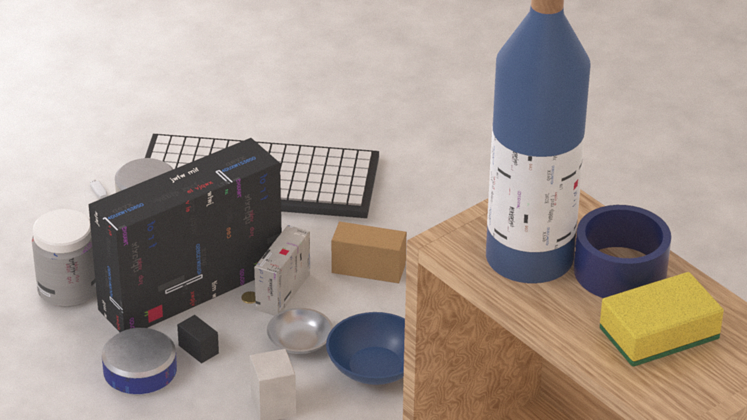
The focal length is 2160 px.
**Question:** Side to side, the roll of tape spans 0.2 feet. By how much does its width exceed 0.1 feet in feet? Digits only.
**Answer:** 0.1

